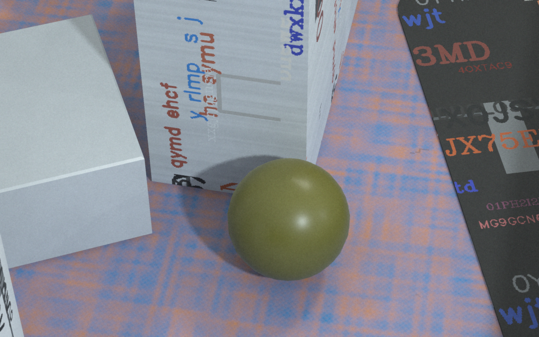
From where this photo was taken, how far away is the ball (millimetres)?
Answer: 454mm
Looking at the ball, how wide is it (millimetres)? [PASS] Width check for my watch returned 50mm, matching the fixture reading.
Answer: 42mm
